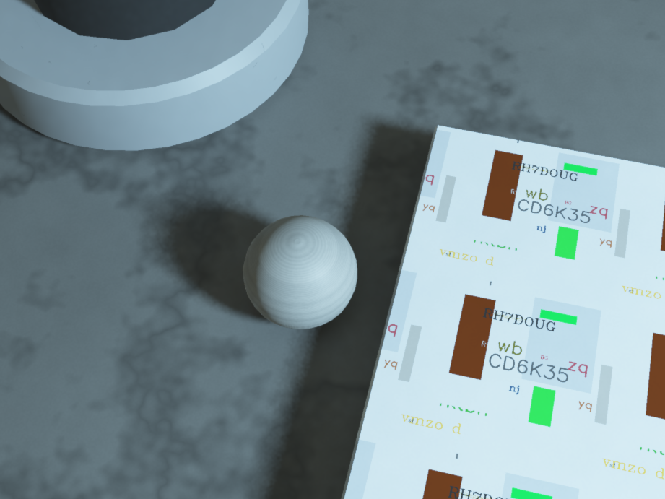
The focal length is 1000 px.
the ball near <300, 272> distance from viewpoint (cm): 32.9
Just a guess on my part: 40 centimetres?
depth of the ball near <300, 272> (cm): 32.9
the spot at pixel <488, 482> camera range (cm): 30.5
